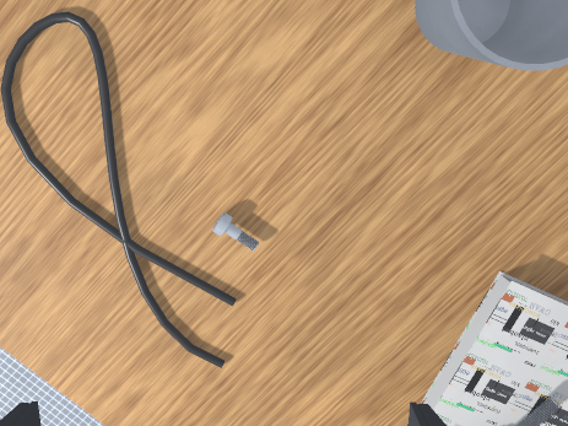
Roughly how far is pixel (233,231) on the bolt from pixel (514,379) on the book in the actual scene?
Looks like 22.4 cm.
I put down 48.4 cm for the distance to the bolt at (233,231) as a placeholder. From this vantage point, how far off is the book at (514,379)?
The book at (514,379) sits about 36.6 cm away.
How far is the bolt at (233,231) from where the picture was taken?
The depth is 33.8 cm.
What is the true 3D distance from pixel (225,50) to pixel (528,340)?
I'd say 28.2 cm.
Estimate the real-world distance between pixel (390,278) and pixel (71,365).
Roughly 24.1 cm.
